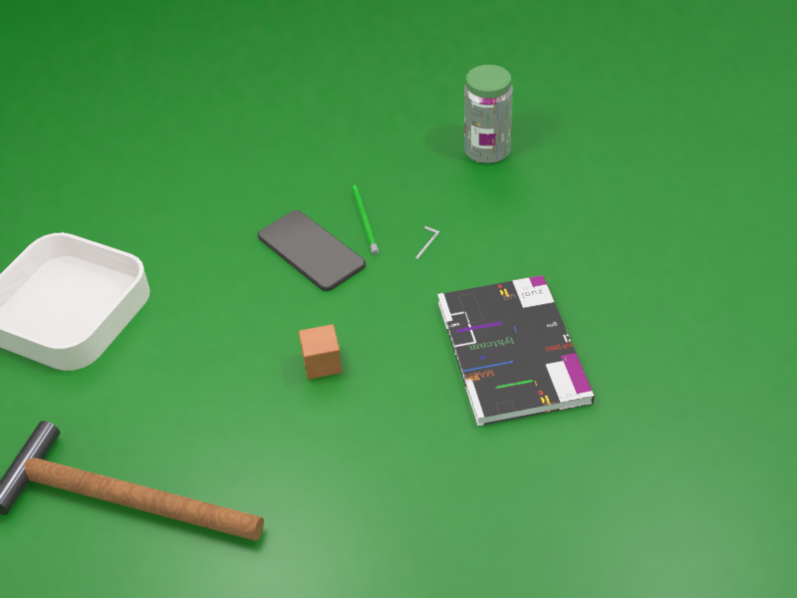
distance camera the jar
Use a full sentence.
The camera is separated from the jar by 149.5 centimeters.

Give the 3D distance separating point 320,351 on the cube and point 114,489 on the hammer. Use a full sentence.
The direct distance between point 320,351 on the cube and point 114,489 on the hammer works out to 27.5 centimeters.

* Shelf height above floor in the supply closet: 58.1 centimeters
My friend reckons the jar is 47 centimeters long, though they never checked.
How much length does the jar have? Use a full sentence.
Along its longest axis, the jar measures 13.6 centimeters.

